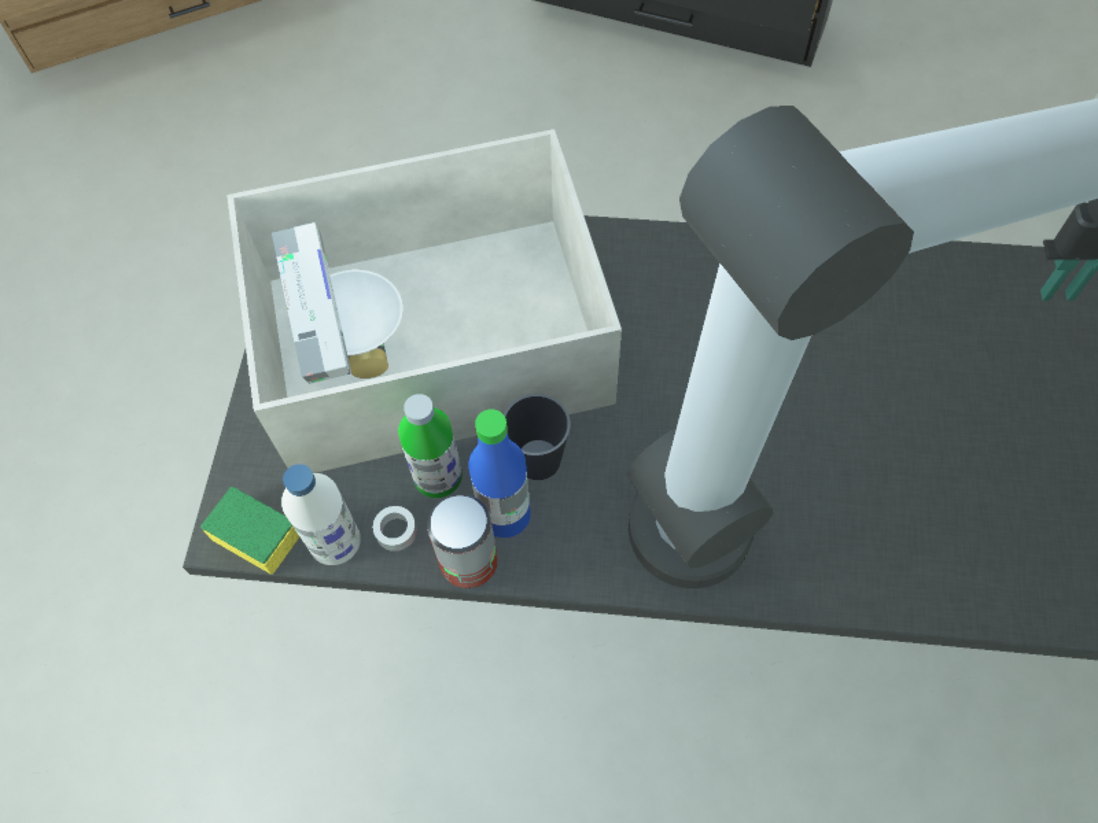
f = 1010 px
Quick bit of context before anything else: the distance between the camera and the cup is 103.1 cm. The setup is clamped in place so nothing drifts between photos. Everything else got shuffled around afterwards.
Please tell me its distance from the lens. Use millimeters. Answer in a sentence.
The cup is at a depth of 1031 mm.

